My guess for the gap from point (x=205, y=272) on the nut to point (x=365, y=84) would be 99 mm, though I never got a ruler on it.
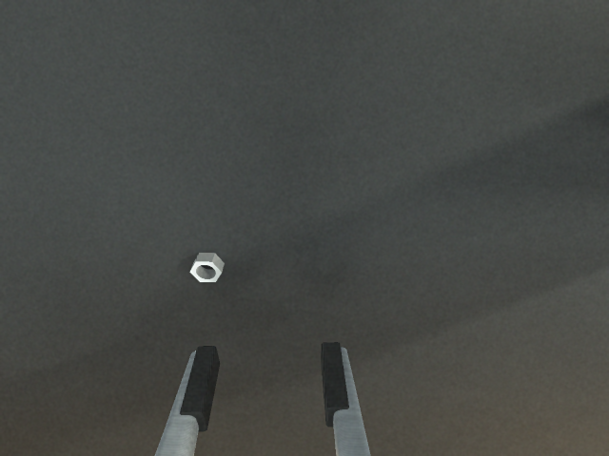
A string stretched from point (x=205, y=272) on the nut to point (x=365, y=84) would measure 82 mm.
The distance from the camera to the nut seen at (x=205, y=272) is 124 mm.
